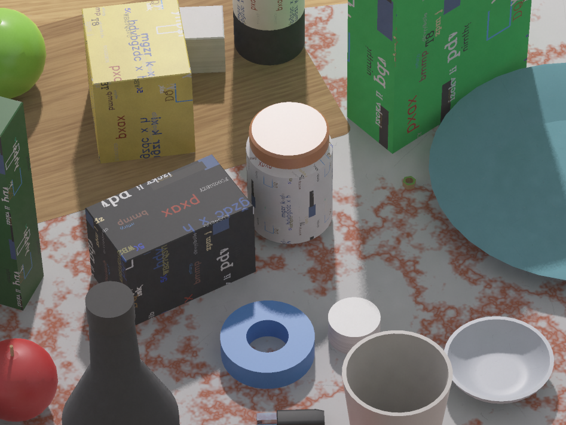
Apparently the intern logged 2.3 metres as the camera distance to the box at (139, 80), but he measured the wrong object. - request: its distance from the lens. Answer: 2.02 metres.
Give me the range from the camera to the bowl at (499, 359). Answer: 1.93 metres.
